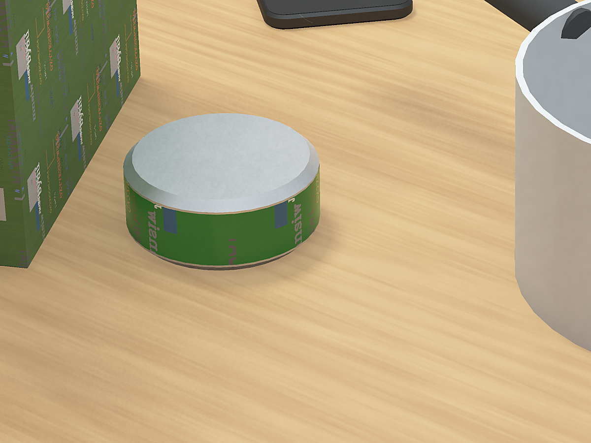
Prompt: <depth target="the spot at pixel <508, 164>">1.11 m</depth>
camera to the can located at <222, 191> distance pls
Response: 1.022 m.

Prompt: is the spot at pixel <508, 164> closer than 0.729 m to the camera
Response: No.

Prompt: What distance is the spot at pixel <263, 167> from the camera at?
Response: 1.04 m.

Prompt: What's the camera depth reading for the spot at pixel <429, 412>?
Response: 0.942 m.

